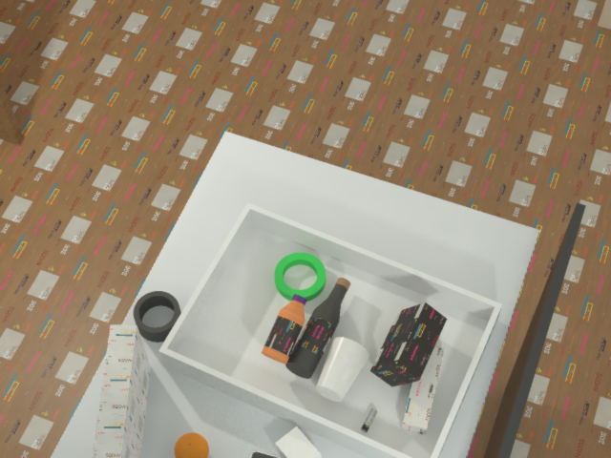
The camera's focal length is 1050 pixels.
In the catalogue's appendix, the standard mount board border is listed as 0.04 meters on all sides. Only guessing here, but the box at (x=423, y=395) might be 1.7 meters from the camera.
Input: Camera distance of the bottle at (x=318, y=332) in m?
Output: 2.18 meters.
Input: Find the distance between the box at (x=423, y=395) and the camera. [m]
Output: 2.13 meters.
